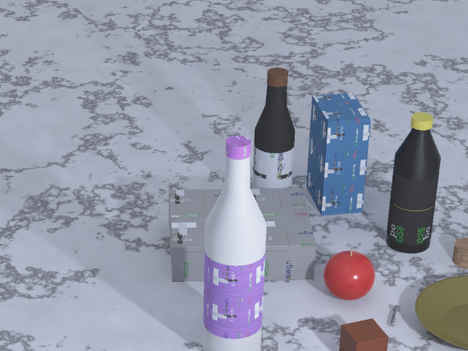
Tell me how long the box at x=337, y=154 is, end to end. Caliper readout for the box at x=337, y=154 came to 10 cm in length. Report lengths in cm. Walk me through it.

True size = 10.0 cm (as stated)
So the length is 10.0 cm.
